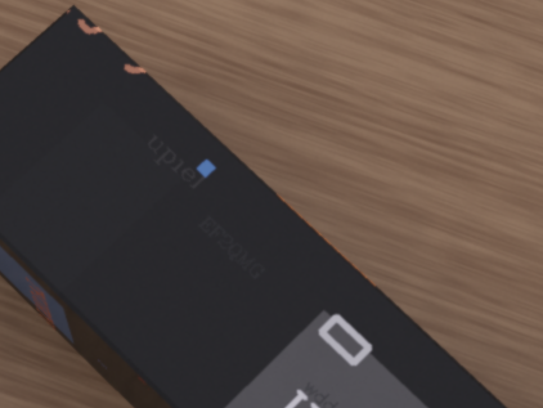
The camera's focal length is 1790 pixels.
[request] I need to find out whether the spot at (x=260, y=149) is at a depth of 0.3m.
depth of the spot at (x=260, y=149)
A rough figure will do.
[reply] Around 0.39m
